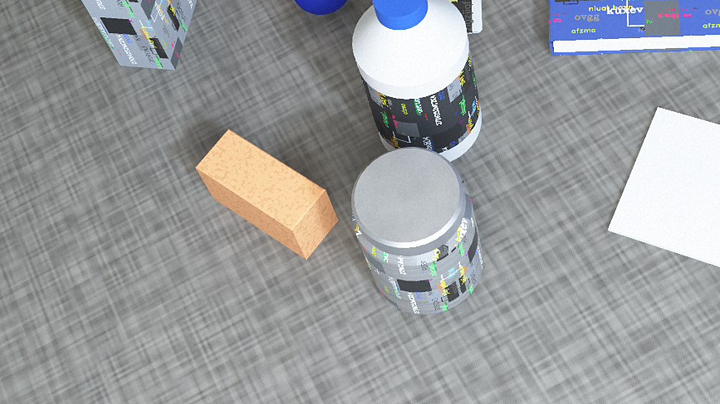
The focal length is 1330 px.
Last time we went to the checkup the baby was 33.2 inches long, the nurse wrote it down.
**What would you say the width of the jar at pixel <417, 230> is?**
about 2.6 inches

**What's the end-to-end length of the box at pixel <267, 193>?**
about 3.5 inches

